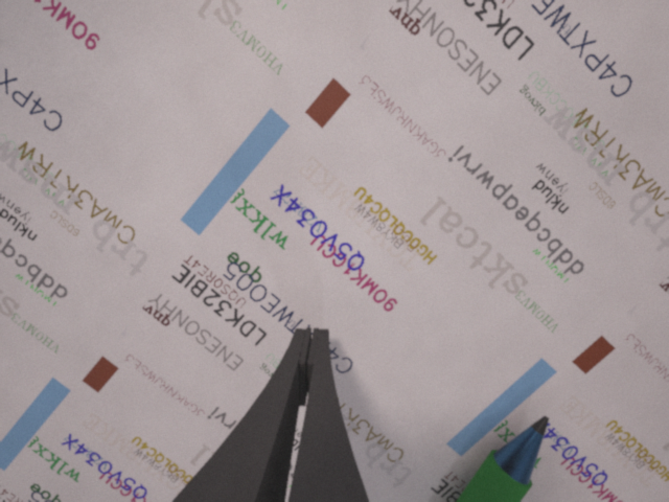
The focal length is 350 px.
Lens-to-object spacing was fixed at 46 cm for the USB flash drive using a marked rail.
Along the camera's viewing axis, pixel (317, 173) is 13.9 cm out.
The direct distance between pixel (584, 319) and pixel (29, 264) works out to 23.5 cm.
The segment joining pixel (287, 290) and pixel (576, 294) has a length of 12 cm.
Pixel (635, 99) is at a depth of 13.2 cm.
